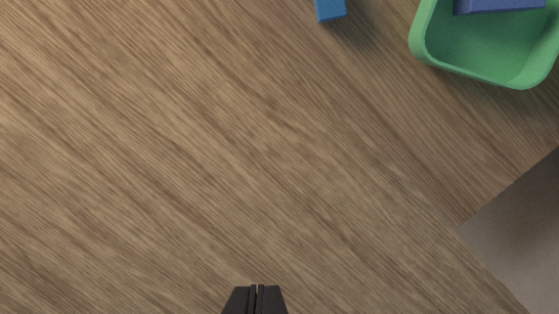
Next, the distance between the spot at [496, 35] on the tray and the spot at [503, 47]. 1.6 centimetres
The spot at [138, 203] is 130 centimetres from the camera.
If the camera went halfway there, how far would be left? 65 centimetres
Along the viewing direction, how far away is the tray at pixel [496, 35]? 41.2 centimetres
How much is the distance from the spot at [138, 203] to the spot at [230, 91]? 49.9 centimetres
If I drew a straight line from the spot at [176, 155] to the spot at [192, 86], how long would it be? 23.5 centimetres
